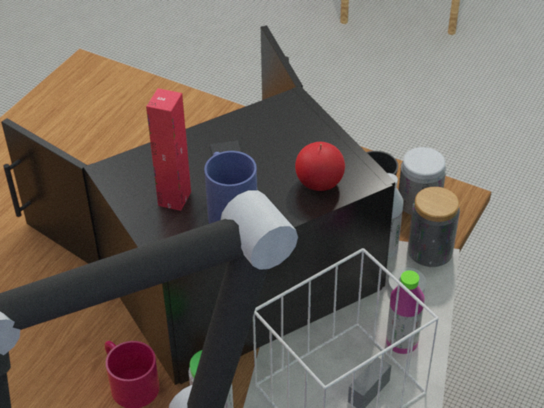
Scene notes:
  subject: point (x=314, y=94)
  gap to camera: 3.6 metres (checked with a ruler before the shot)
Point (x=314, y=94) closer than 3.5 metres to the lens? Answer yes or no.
No.
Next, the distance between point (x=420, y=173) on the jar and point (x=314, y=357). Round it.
Roughly 0.4 metres.
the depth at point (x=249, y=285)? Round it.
Roughly 1.4 metres.
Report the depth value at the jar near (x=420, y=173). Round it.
Roughly 2.1 metres.
